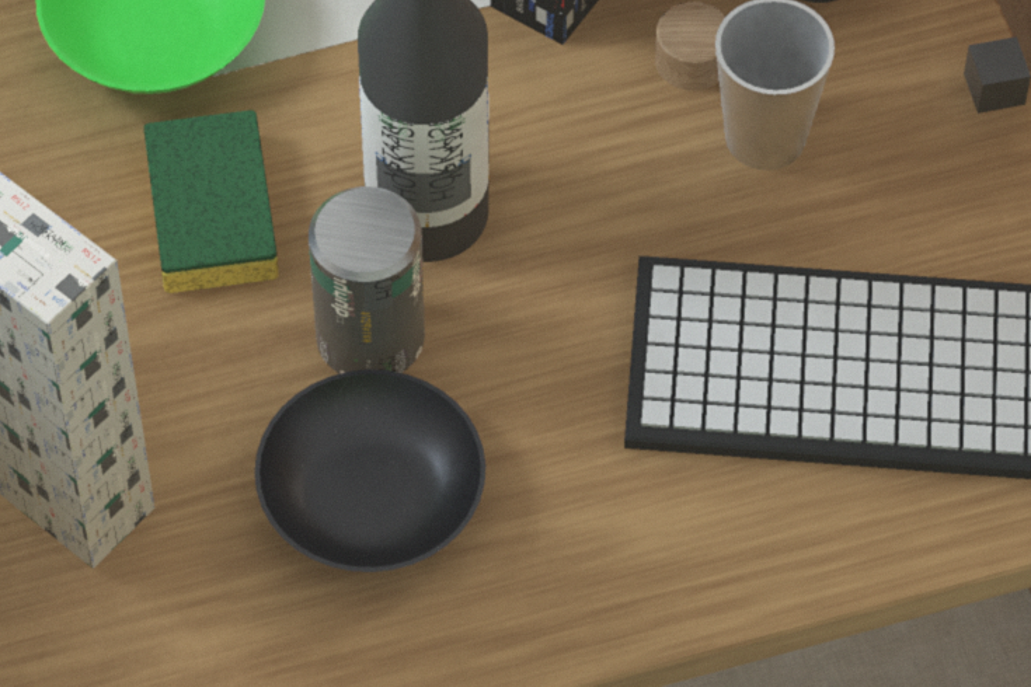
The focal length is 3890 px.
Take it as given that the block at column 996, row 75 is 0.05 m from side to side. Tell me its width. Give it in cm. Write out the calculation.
True span = 5.0 cm (as stated)
Answer: 5.0 cm
